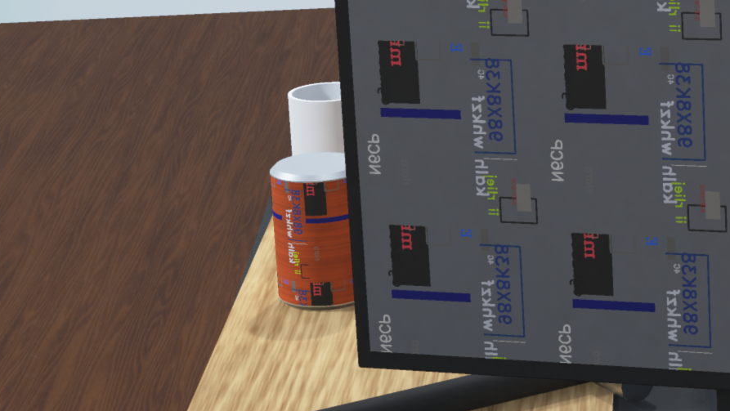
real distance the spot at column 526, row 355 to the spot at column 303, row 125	0.78 meters
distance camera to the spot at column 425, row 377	2.18 meters
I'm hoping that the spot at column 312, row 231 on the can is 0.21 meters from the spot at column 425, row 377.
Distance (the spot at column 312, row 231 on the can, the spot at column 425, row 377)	0.19 meters
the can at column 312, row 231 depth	2.32 meters
